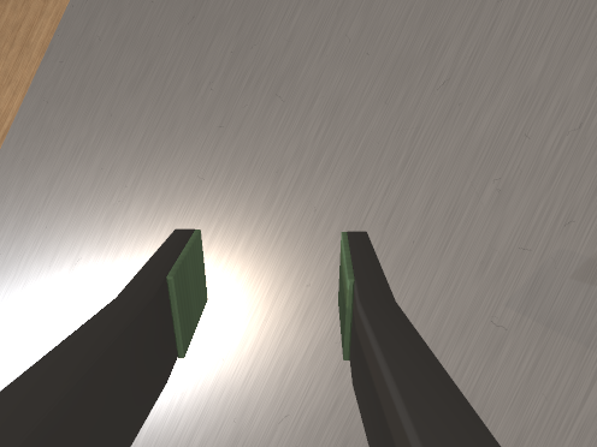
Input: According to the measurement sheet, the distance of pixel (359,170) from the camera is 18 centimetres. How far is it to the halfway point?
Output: That would be 9 centimetres.
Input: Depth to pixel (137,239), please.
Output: It's 23 centimetres away.
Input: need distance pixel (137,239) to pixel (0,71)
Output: I get 181.6 centimetres.
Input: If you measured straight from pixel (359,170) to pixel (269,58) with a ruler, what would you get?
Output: It comes to 8 centimetres.
